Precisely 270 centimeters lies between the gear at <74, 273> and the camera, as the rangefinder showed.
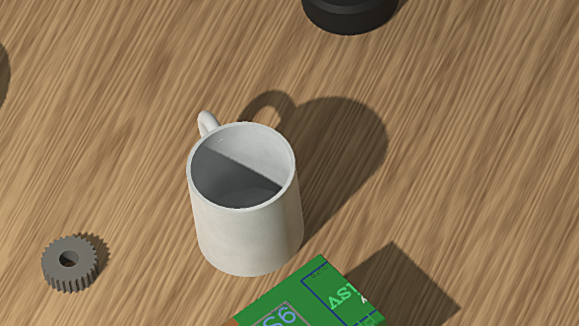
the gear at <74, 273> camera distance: 270 centimeters
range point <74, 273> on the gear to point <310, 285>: 15 centimeters
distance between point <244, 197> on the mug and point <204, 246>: 5 centimeters
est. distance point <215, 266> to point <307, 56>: 16 centimeters
